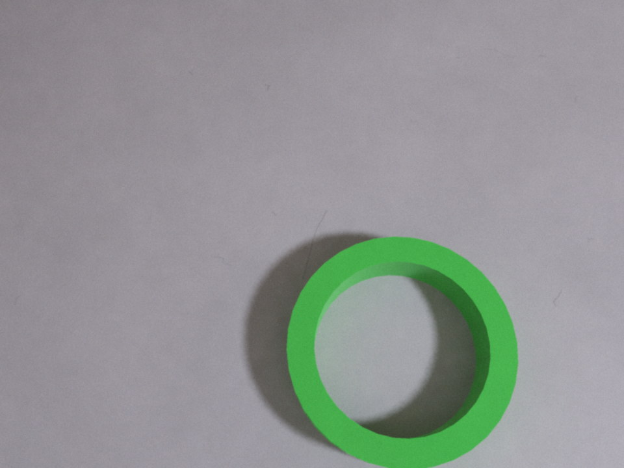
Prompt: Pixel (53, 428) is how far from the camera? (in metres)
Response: 0.274 m

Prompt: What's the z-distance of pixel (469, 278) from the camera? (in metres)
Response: 0.273 m

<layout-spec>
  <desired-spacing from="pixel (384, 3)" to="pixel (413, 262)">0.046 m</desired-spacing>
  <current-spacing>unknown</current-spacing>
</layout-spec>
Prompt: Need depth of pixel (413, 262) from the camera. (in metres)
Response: 0.275 m

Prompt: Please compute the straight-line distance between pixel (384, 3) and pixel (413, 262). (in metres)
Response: 0.164 m

